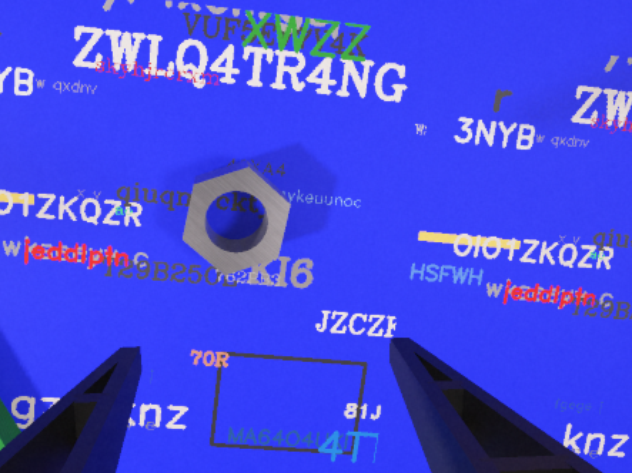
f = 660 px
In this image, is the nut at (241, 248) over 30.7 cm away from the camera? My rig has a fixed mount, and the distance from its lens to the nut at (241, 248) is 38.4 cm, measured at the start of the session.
Yes
